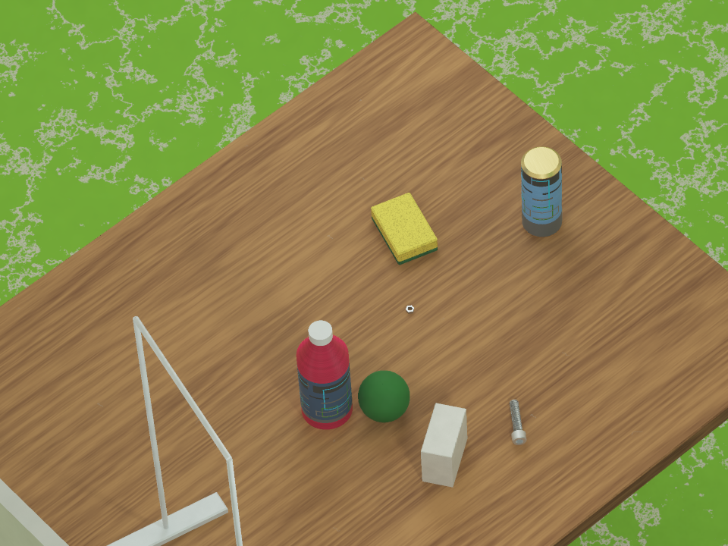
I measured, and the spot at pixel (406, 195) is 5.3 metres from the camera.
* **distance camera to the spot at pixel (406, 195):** 5.3 metres.
